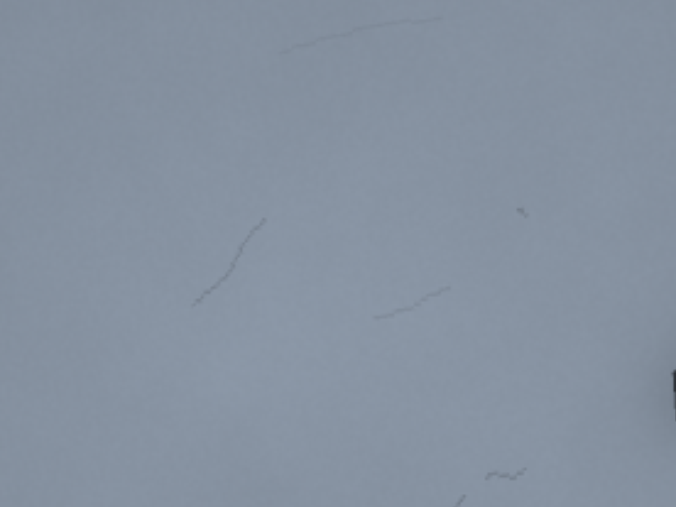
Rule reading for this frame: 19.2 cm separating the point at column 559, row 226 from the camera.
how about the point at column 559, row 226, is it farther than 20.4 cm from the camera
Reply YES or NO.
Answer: NO
